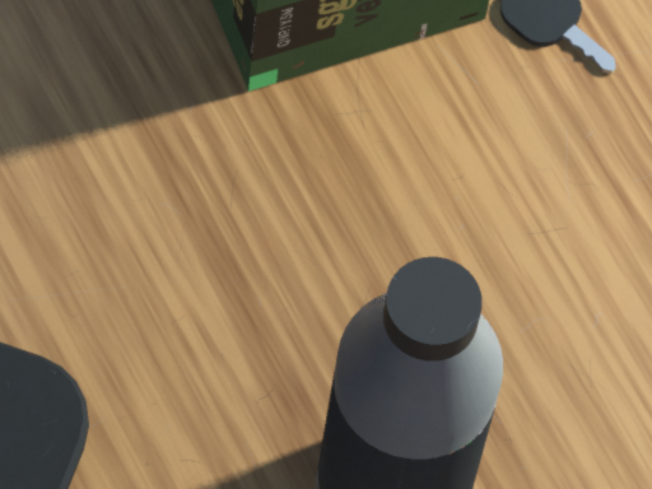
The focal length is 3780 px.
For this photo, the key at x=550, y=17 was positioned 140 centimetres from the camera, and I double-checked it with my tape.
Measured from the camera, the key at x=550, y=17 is 140 centimetres away.
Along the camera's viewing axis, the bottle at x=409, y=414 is 120 centimetres out.
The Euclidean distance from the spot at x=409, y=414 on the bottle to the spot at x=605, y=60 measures 24 centimetres.
